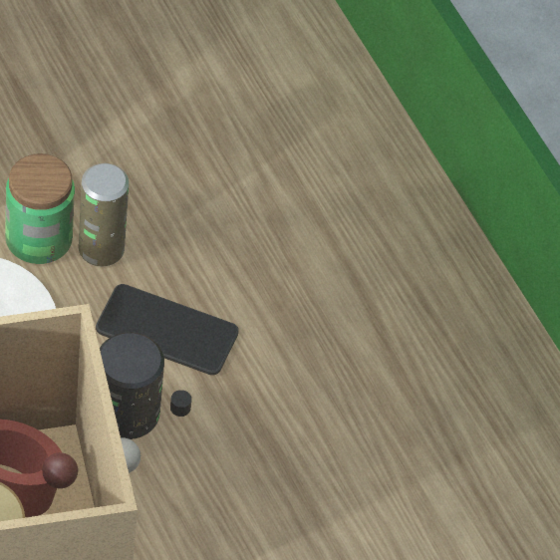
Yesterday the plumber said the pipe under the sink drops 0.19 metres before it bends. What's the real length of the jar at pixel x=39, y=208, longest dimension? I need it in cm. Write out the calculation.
Distance ≈ 391.5 cm
Edges: (38, 263), (41, 154)
Apparent size = sqrt((41 - 38)^2 + (263 - 154)^2) = 109 px
Focal length ≈ 3450 px
Actual size = distance * apparent size / focal length = 391.5 * 109 / 3450 = 12.4 cm
